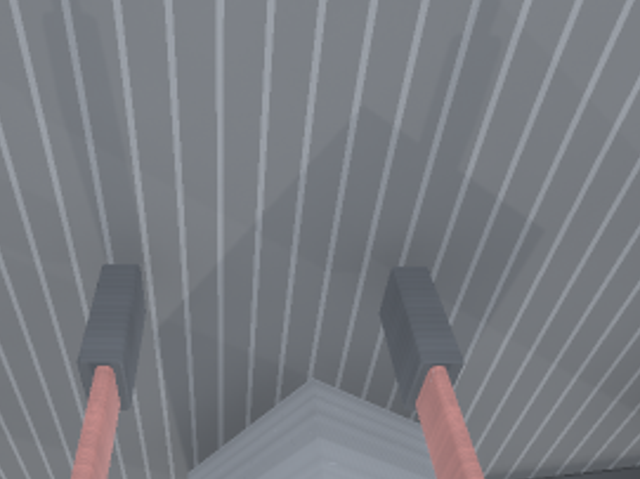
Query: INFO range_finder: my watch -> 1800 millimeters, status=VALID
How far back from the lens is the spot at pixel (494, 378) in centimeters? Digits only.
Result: 19.4
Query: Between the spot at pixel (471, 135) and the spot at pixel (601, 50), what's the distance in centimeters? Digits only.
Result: 2.9
